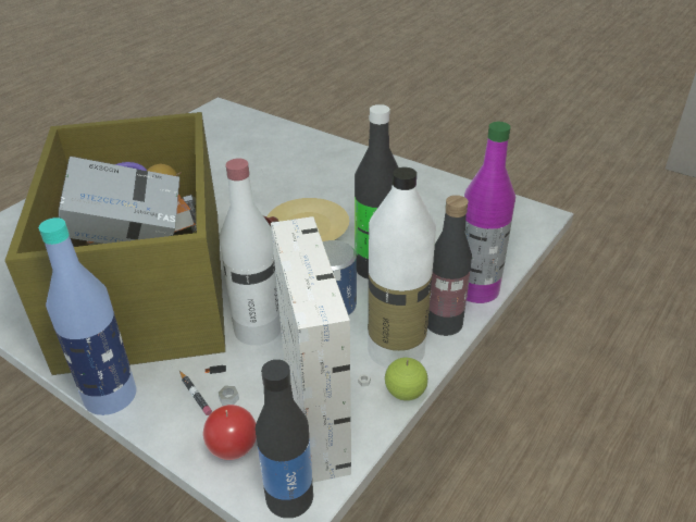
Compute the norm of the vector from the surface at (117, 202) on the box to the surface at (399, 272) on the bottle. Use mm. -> 403 millimeters
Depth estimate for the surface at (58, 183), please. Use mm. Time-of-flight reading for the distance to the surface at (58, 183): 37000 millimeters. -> Roughly 1125 millimeters. The 37000 millimeters figure must have the wrong number or unit.
